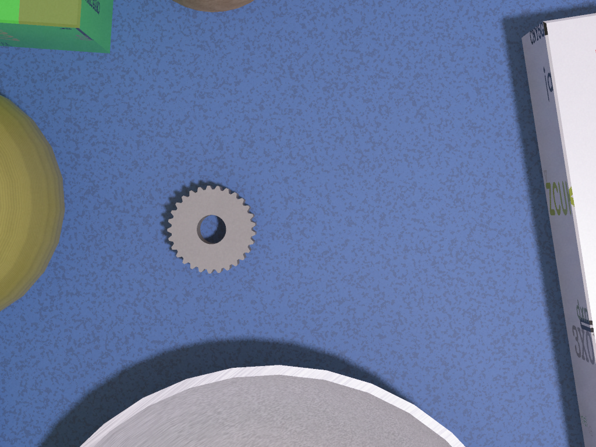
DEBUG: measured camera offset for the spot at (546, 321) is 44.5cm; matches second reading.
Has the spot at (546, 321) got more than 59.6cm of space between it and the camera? No
